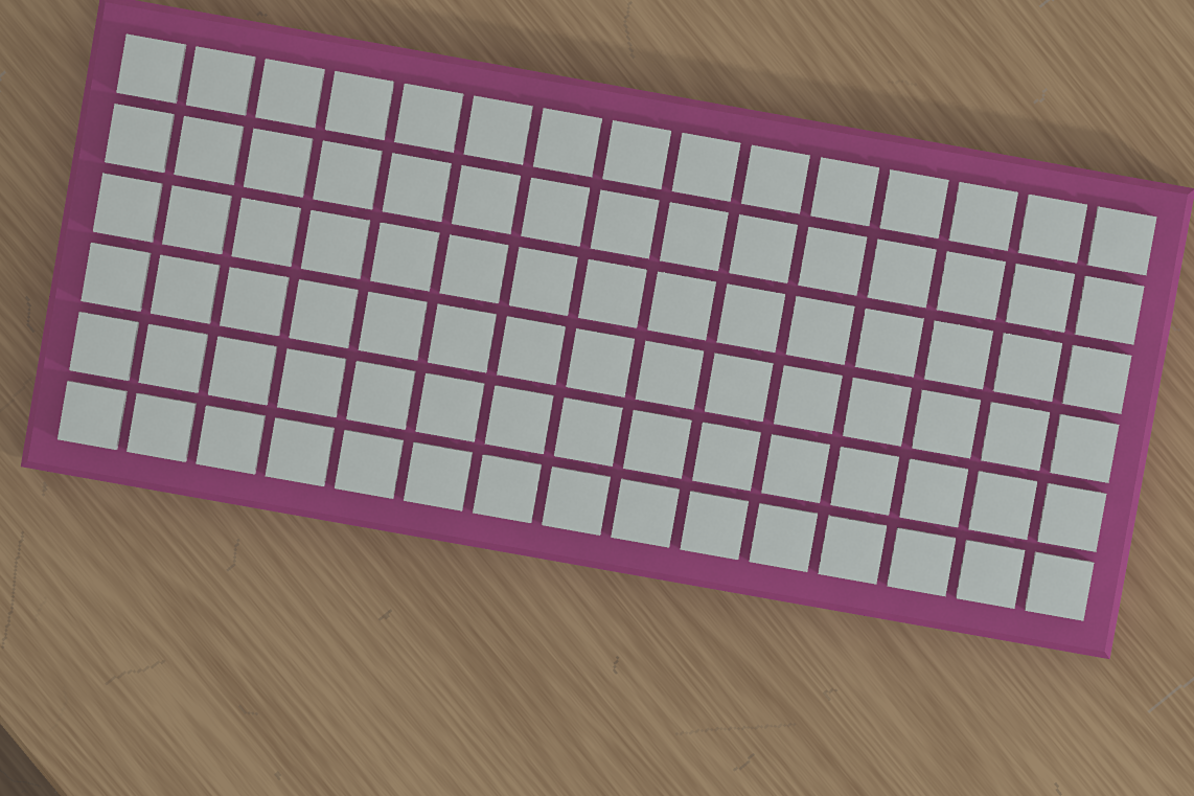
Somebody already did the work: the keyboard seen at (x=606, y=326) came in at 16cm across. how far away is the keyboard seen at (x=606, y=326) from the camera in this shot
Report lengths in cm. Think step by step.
Actual span ≈ 16.0 cm (from the question)
Opposite edges: (564, 562), (648, 91)
Span in pixels = √((648 − 564)² + (562 − 91)²) = 478 px
Focal length ≈ 3760 px
Distance = focal length × actual span ÷ span in pixels = 3760 × 16.0 ÷ 478 = 125.9 cm
